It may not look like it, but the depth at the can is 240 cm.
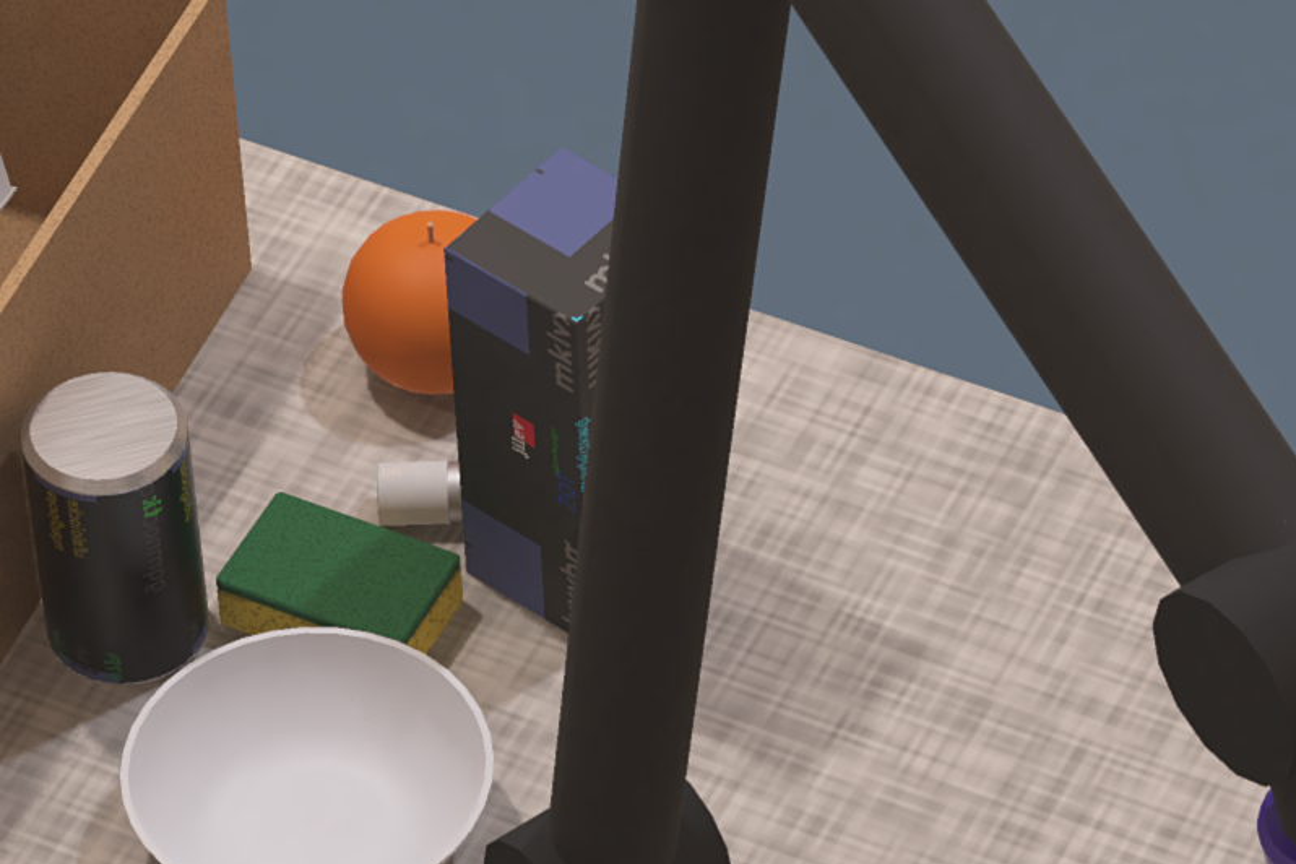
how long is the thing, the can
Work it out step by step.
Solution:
Distance from the camera = 240.0 cm (as stated)
Opposite edges: (96, 374), (137, 682)
Apparent size = √((137 - 96)² + (682 - 374)²) = 311 px
Focal length ≈ 7270 px
Physical size = distance from the camera × apparent size / focal length = 240.0 × 311 / 7270 = 10.3 cm
